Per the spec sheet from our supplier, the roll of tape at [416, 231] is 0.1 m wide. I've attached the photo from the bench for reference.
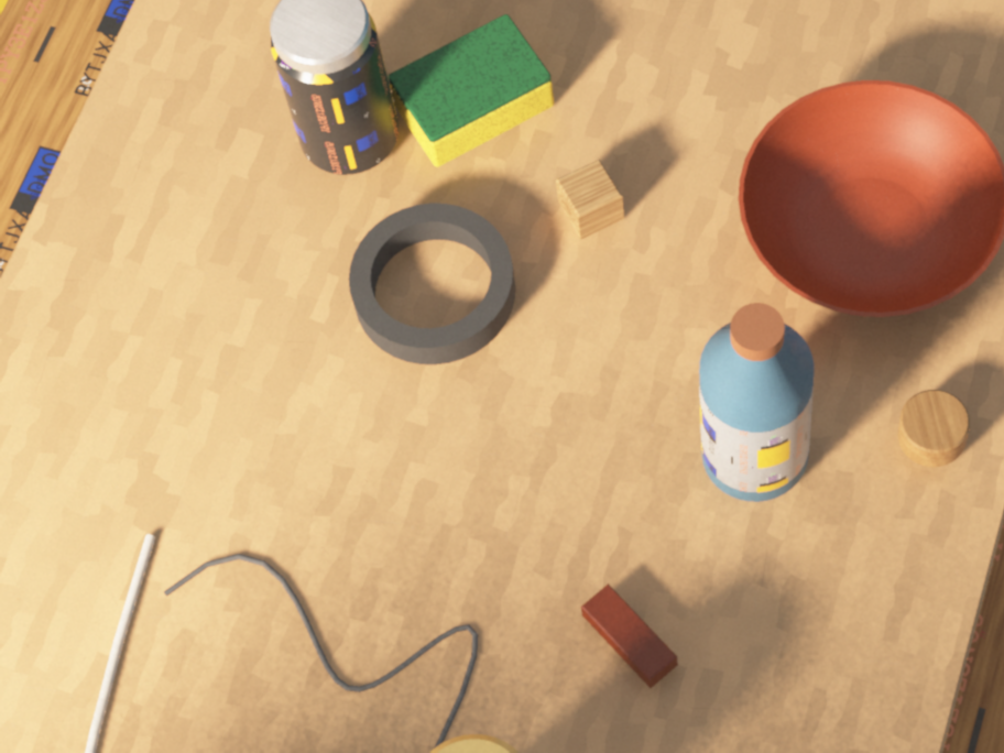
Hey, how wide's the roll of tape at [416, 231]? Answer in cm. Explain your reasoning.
True size ≈ 10.0 cm (from the question)
So the width is 10.0 cm.
